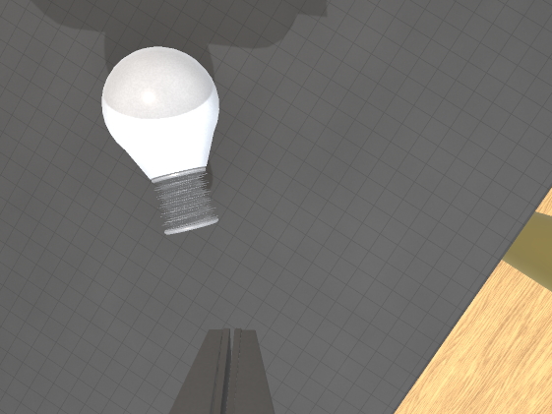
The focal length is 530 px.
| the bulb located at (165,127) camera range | 22 centimeters |
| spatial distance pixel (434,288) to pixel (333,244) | 5 centimeters |
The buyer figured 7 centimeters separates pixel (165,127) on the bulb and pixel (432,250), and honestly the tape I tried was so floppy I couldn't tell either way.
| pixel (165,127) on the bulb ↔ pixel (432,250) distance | 14 centimeters |
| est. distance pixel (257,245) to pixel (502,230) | 12 centimeters |
